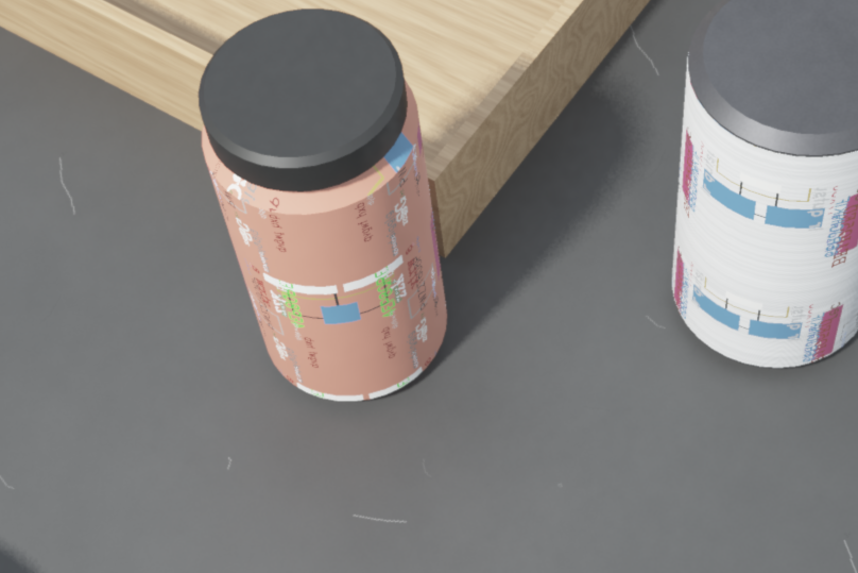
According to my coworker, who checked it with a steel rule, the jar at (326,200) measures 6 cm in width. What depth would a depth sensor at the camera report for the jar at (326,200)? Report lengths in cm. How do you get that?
Physical size = 6.0 cm (from the question)
Opposite edges: (230, 235), (426, 173)
Apparent size = √((426 - 230)² + (235 - 173)²) = 206 px
Focal length ≈ 1620 px
Distance = focal length · physical size / apparent size = 1620 · 6.0 / 206 = 47.2 cm
